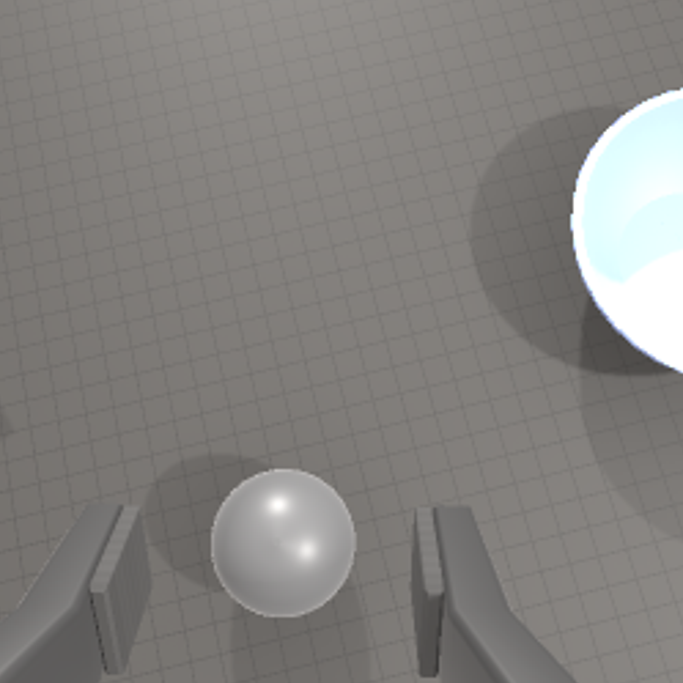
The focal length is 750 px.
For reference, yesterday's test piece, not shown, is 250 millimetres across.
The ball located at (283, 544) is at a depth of 201 millimetres.
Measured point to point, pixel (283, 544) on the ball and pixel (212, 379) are 75 millimetres apart.
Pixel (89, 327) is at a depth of 262 millimetres.
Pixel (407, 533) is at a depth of 242 millimetres.
